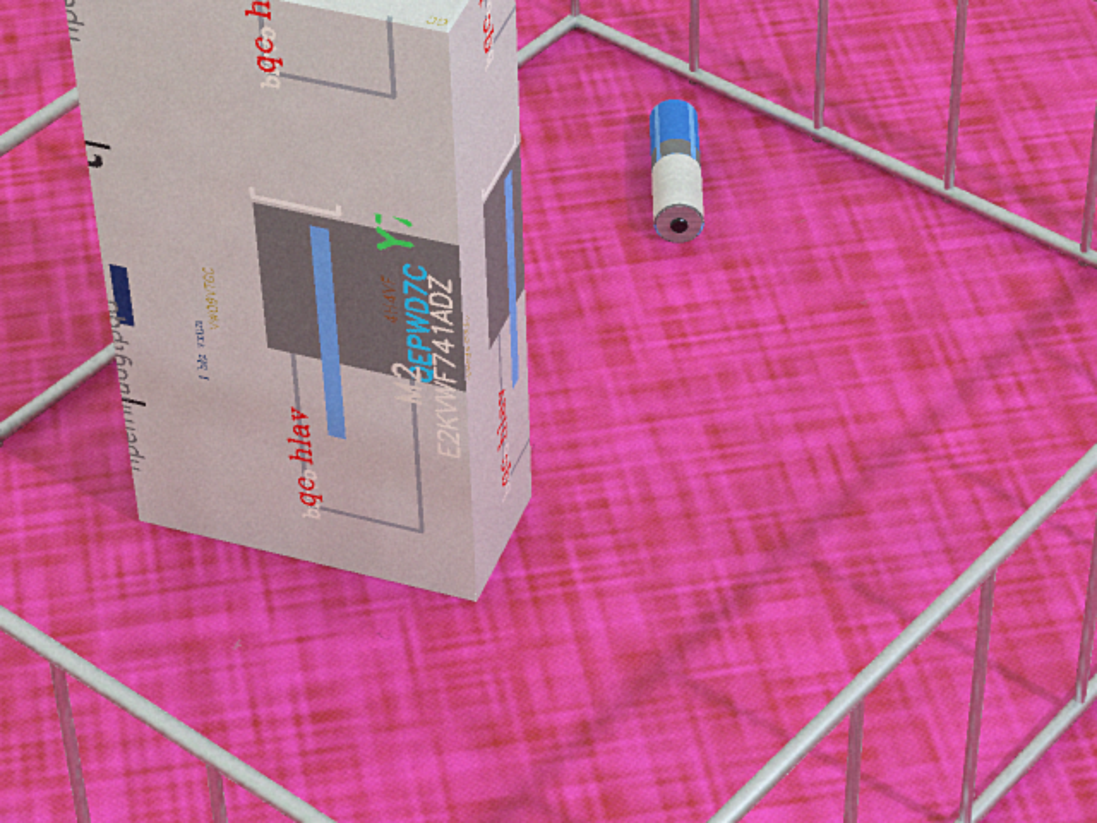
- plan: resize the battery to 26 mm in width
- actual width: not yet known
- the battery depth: 937 mm.
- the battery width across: 14 mm.
